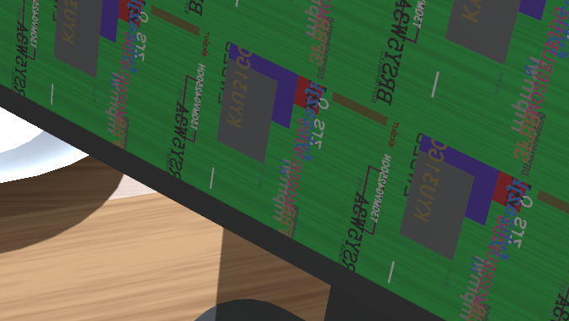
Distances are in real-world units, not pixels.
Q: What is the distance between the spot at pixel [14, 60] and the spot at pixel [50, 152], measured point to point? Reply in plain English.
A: Straight-line distance, the spot at pixel [14, 60] to the spot at pixel [50, 152]: 0.172 meters.
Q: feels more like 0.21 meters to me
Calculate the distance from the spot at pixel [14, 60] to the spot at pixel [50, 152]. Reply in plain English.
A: The Euclidean distance from the spot at pixel [14, 60] to the spot at pixel [50, 152] measures 0.172 meters.
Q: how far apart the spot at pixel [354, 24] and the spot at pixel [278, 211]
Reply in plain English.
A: Measured point to point, the spot at pixel [354, 24] and the spot at pixel [278, 211] are 0.084 meters apart.
